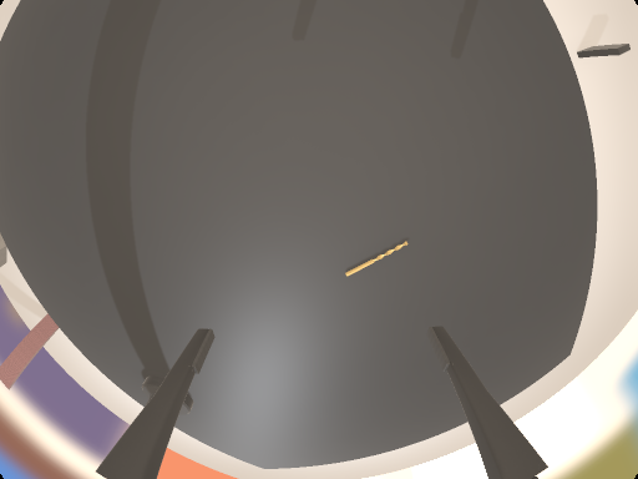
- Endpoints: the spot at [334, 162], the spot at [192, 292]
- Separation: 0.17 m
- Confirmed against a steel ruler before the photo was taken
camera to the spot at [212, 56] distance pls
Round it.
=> about 0.13 m
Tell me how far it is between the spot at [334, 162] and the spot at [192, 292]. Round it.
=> 0.17 m
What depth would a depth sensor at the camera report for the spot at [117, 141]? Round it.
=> about 0.15 m
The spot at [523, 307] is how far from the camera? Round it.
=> about 0.22 m
